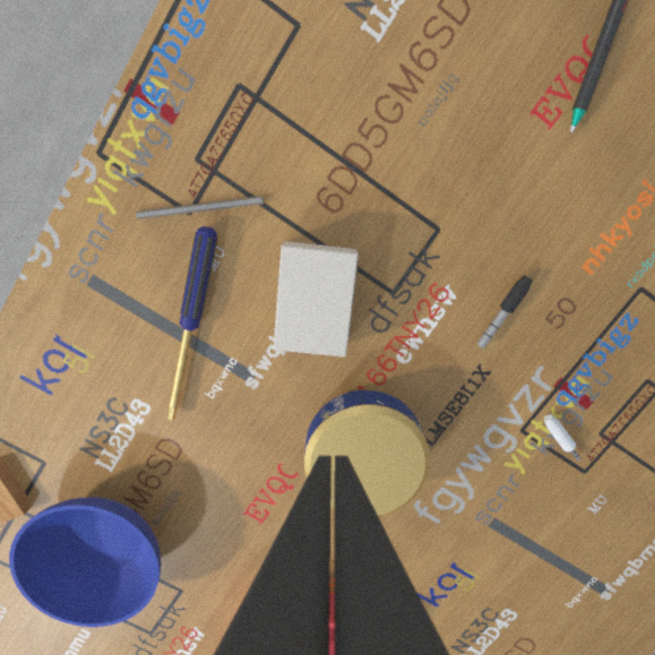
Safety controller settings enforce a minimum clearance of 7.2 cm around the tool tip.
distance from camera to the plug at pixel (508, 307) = 30.9 cm.
